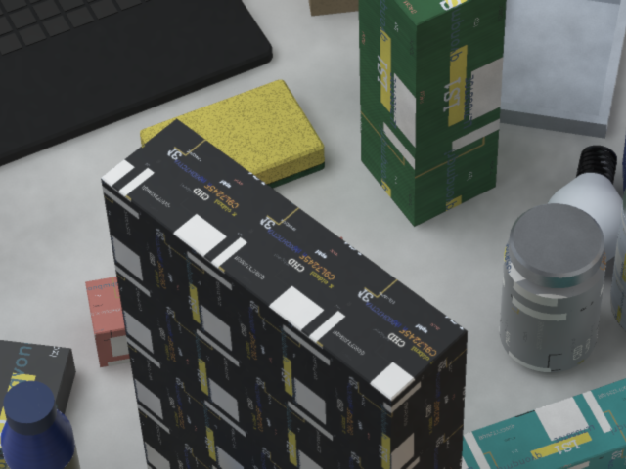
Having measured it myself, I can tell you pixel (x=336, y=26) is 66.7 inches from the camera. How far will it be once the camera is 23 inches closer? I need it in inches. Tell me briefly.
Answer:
That comes to 43.7 inches.
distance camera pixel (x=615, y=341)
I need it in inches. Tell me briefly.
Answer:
59.5 inches from the camera.
